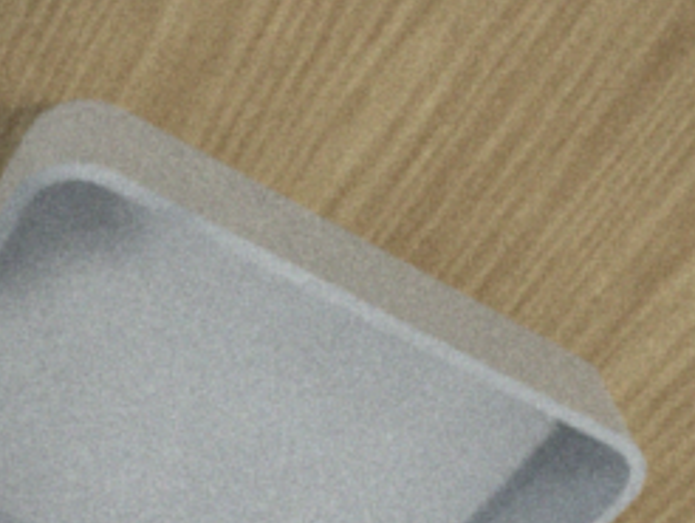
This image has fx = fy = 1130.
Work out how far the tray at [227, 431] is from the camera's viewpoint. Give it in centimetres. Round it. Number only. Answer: 25
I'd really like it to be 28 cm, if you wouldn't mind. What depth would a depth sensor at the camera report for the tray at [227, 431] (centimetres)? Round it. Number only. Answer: 25
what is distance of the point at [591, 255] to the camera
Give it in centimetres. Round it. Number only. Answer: 25
